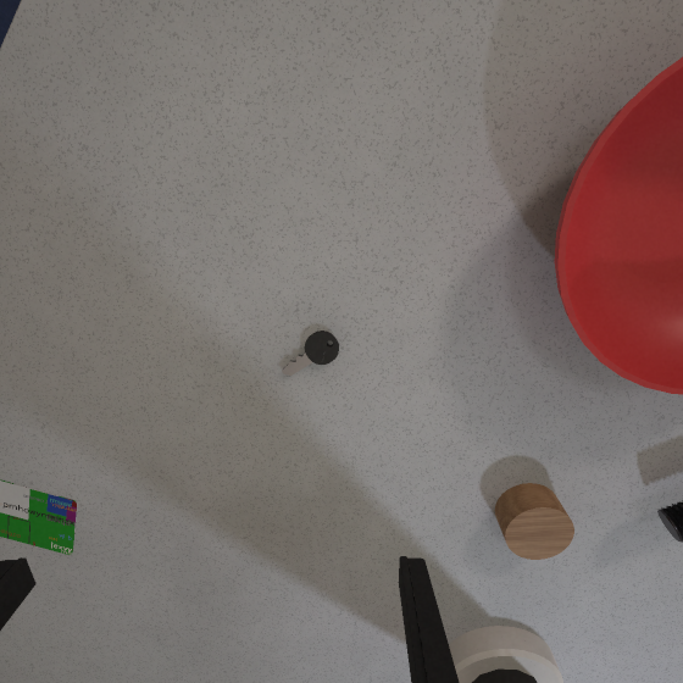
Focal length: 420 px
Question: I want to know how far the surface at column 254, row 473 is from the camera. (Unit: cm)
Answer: about 28.3 cm

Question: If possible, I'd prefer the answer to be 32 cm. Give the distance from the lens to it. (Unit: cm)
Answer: about 28.3 cm

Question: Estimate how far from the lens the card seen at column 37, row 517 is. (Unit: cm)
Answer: about 30.6 cm

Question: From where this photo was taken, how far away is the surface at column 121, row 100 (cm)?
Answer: about 20.9 cm

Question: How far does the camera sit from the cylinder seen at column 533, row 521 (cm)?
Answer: about 25.8 cm

